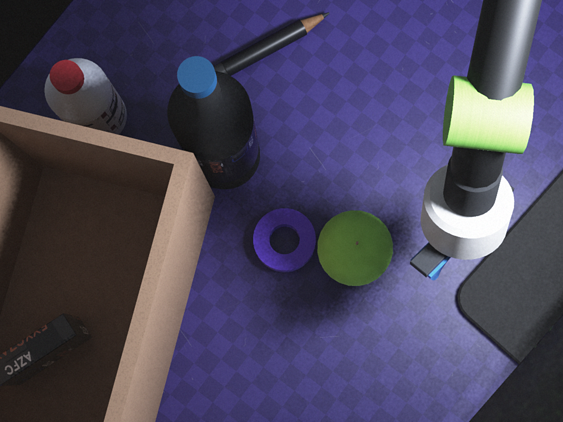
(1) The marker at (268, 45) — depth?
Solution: 1.098 metres.
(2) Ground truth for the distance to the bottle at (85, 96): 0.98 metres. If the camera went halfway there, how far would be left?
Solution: 0.49 metres.
